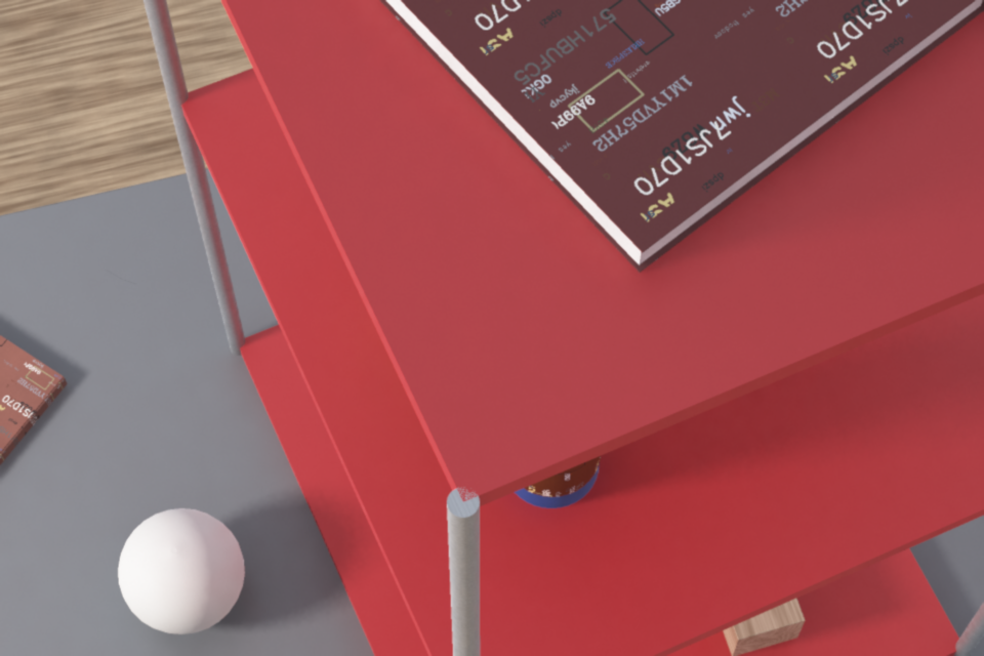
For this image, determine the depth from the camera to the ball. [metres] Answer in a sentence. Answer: The range from the camera to the ball is 1.24 metres.
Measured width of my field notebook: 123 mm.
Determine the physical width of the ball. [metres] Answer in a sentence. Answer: The width of the ball is 0.07 metres.
